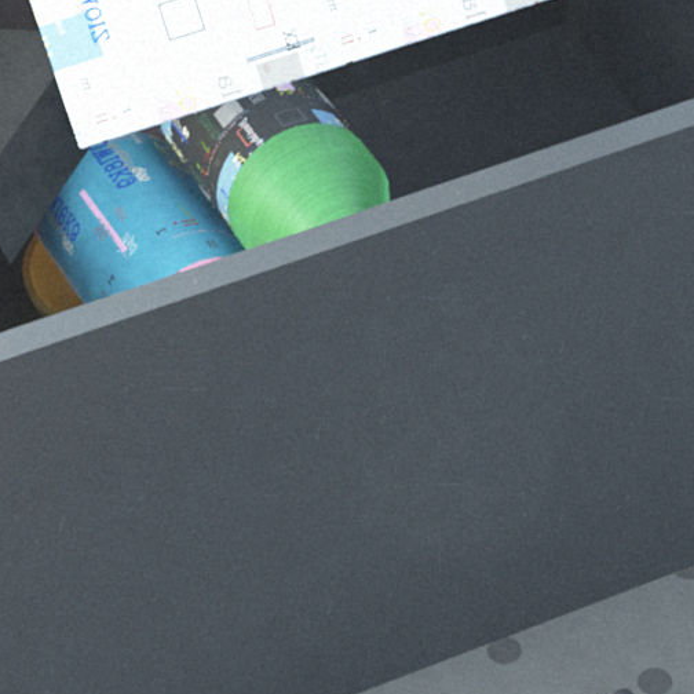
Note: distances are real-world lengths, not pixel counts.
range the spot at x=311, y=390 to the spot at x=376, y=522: 77 mm
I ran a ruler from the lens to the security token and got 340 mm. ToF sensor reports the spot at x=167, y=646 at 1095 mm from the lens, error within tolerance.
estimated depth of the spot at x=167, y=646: 1095 mm
